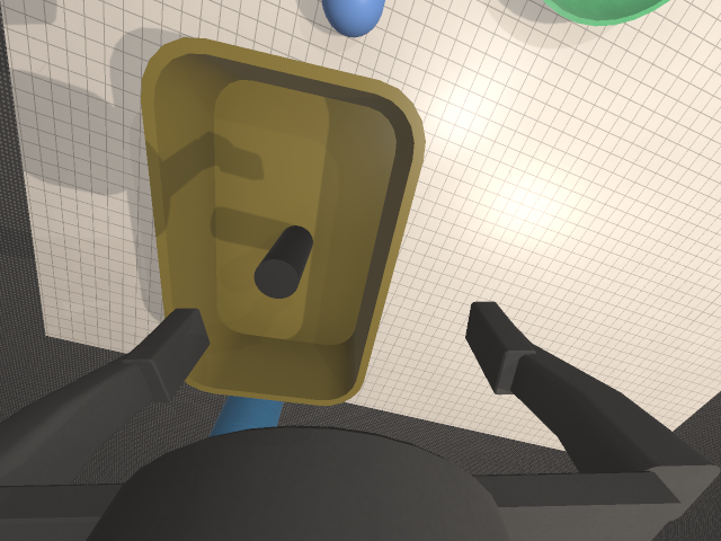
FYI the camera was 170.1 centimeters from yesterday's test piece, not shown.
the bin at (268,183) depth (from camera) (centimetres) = 25.5
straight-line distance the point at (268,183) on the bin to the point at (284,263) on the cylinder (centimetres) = 9.7
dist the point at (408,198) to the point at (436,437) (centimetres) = 188.8
